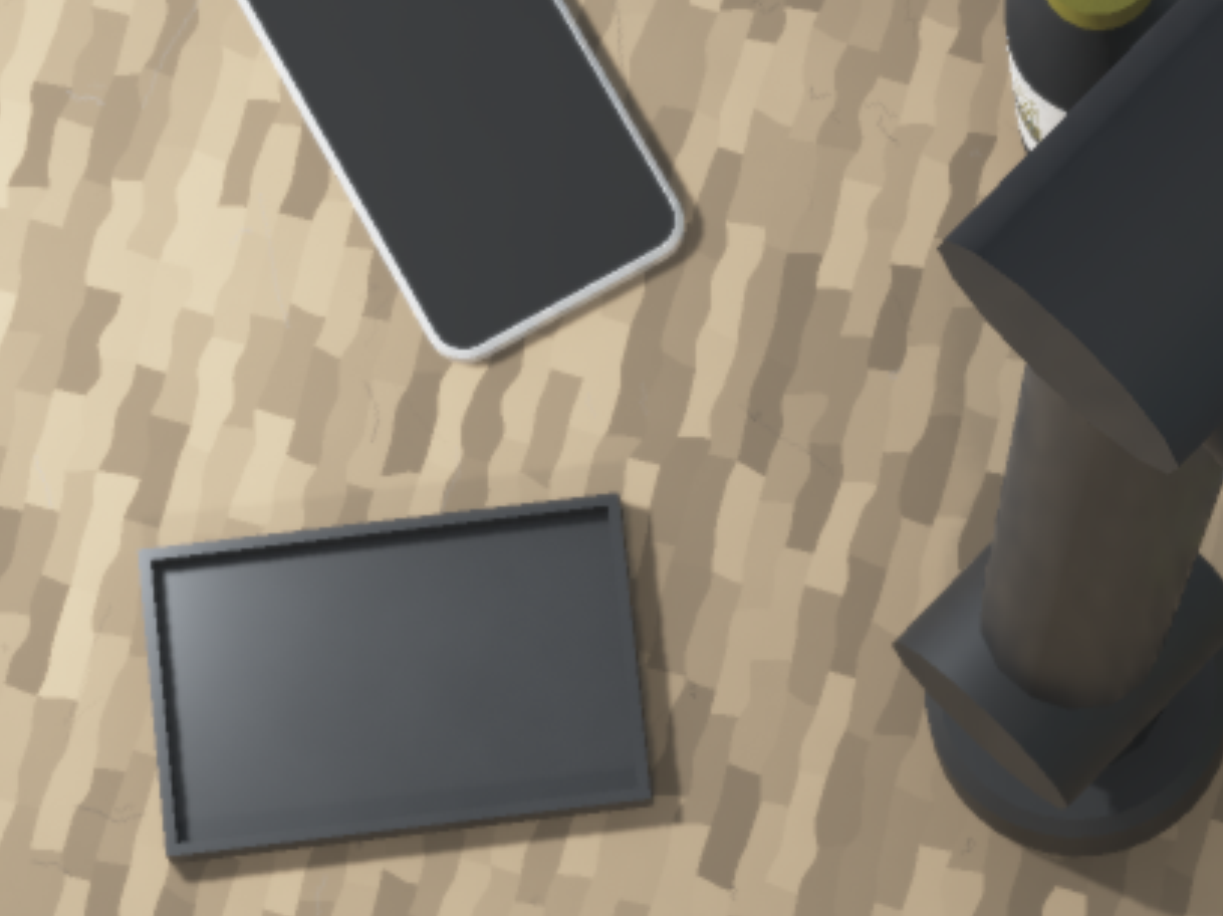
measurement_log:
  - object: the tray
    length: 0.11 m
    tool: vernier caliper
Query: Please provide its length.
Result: 0.11 m
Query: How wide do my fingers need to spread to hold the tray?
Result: 0.07 m
